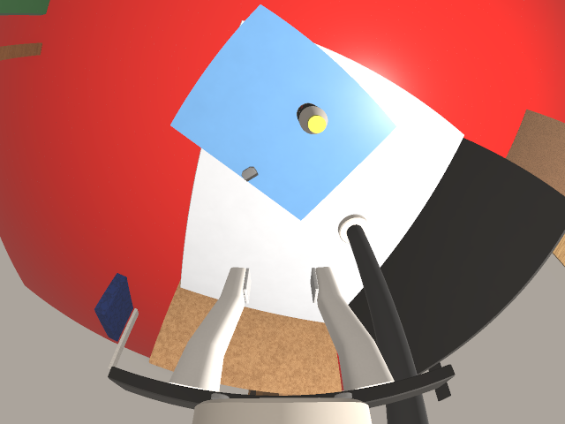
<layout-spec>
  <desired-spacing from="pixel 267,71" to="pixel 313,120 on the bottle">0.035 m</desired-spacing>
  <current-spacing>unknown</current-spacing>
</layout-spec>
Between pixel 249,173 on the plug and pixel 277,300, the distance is 0.505 m.
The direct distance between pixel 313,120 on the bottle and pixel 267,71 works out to 0.194 m.
